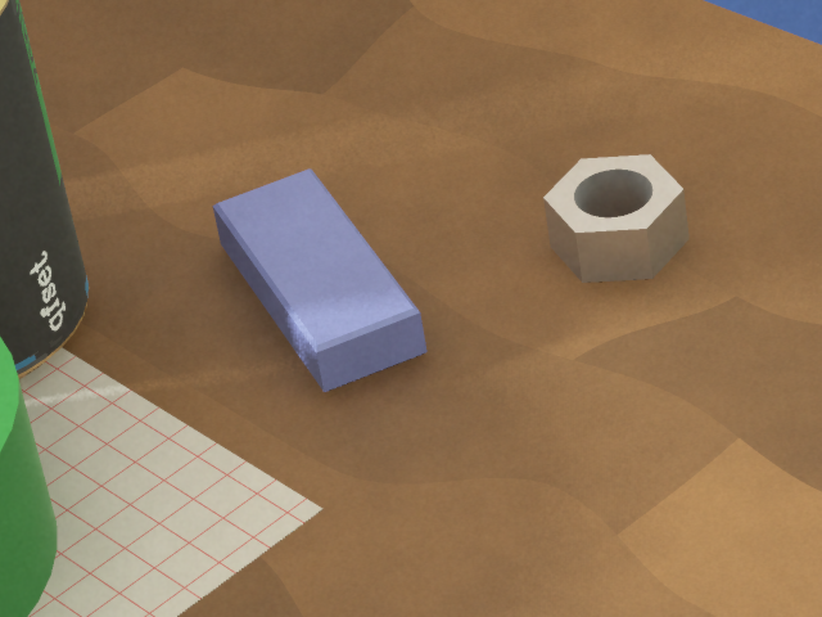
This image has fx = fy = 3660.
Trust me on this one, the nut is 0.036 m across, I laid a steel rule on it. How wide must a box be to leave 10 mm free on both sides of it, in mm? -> 56 mm.
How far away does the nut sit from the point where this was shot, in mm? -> 945 mm.
